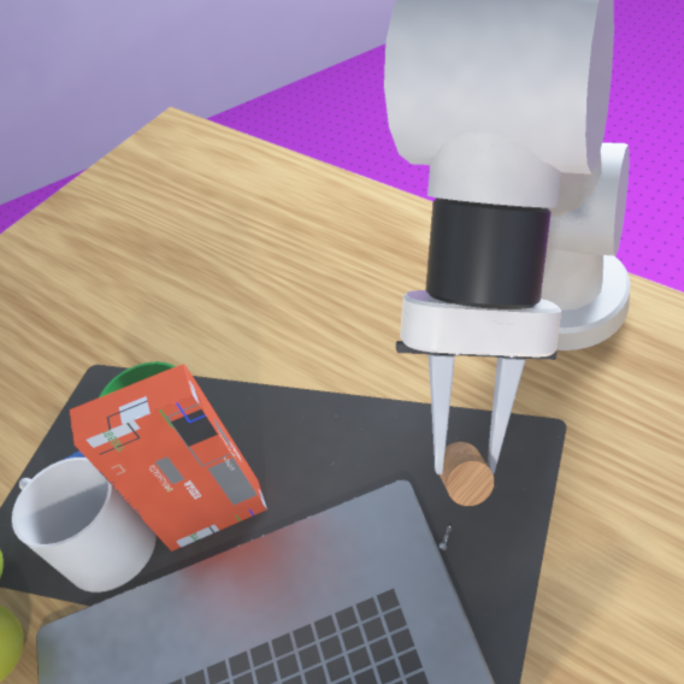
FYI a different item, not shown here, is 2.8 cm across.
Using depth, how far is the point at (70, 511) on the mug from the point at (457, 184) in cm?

53.8 cm

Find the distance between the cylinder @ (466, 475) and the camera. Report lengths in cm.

49.8 cm

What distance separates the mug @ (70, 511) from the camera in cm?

80 cm

